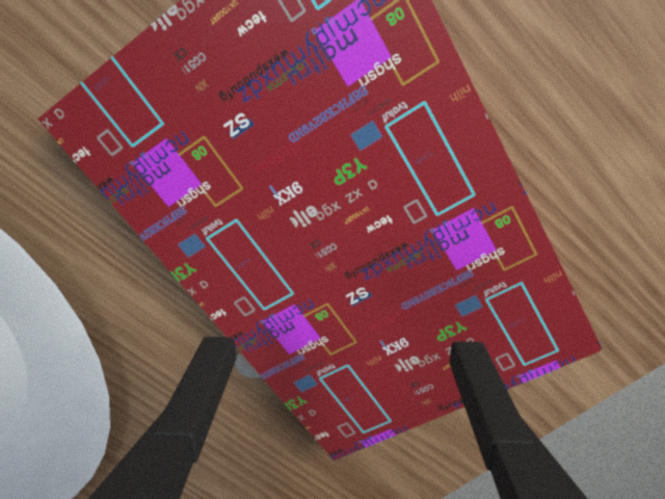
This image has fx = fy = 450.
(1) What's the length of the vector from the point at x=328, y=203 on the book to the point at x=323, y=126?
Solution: ~3 centimetres.
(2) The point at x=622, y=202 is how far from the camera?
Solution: ~19.6 centimetres.
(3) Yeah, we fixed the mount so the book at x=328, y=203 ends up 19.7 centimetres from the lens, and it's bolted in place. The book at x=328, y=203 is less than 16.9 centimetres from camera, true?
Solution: No.
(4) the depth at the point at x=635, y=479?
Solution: ~148.2 centimetres.
